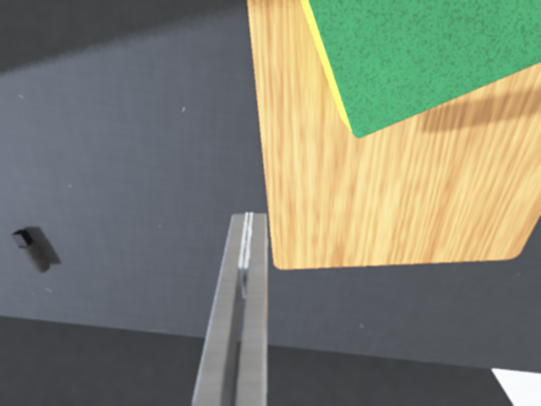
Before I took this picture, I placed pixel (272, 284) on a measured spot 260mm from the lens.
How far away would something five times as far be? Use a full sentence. It works out to 1300mm.
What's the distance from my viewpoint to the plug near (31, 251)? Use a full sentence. The depth of the plug near (31, 251) is 230mm.
